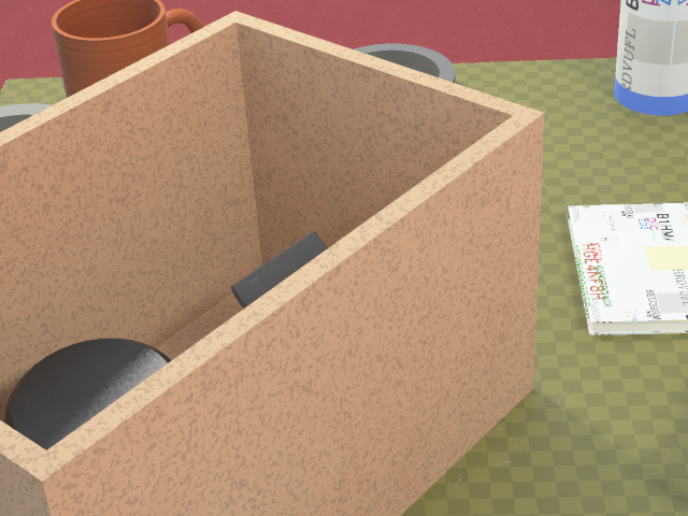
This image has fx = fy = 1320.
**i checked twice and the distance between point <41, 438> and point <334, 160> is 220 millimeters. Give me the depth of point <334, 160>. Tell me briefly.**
The depth of point <334, 160> is 715 millimeters.

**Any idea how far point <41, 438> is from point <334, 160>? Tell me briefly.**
The 3D distance between point <41, 438> and point <334, 160> comes to 220 millimeters.

